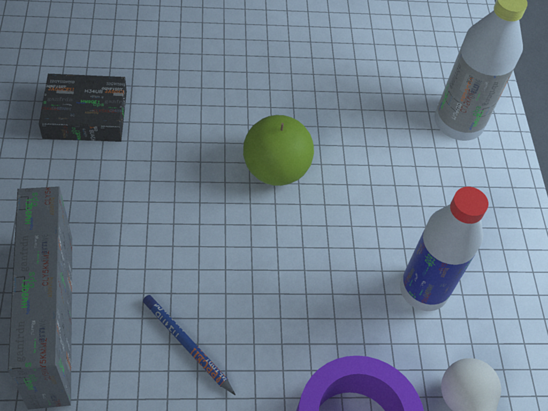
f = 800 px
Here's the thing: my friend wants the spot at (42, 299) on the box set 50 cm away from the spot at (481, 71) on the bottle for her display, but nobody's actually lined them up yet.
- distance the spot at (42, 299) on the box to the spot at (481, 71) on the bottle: 49.7 cm
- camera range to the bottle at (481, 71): 83.7 cm
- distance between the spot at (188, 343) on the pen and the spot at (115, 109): 28.2 cm
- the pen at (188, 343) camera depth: 75.2 cm
